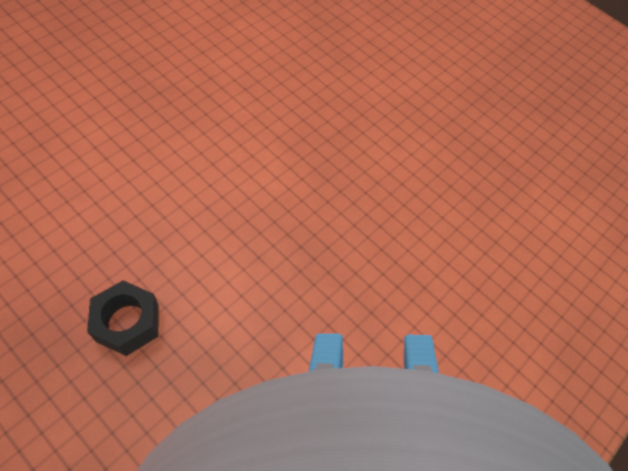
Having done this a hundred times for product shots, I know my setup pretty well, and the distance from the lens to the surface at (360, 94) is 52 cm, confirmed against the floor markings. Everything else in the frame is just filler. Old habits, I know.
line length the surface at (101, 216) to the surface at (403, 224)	24.1 cm
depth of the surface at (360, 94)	52 cm
